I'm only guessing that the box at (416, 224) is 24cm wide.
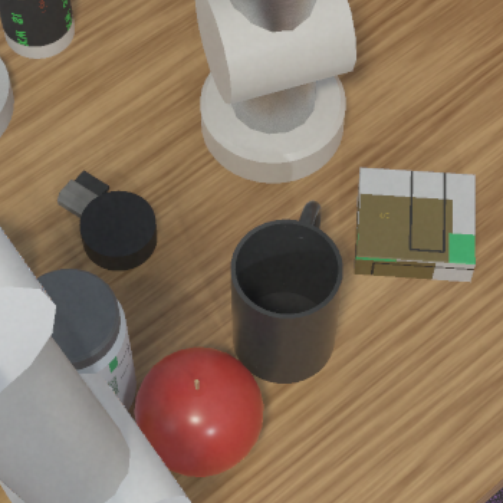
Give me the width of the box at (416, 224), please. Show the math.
Distance from the camera ≈ 97.3 cm
Edge pixels: (357, 220), (475, 228)
Span in the image = √((475 - 357)² + (228 - 220)²) = 118 px
Focal length ≈ 1410 px
True span = distance from the camera · span in the image / focal length = 97.3 · 118 / 1410 = 8.1 cm
